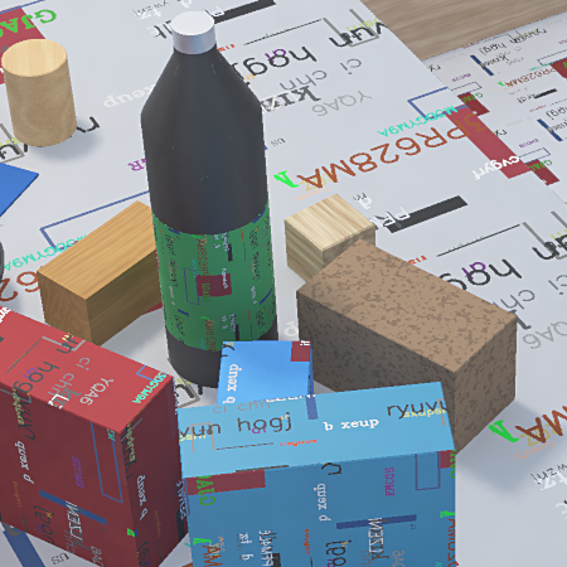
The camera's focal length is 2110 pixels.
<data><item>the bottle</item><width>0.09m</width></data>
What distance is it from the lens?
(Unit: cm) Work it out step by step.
Real size = 9.0 cm (your figure)
Opposite edges: (151, 205), (268, 191)
Size in the image = √((268 - 151)² + (205 - 191)²) = 118 px
Depth = focal length · real size / size in the image = 2110 · 9.0 / 118 = 160.9 cm
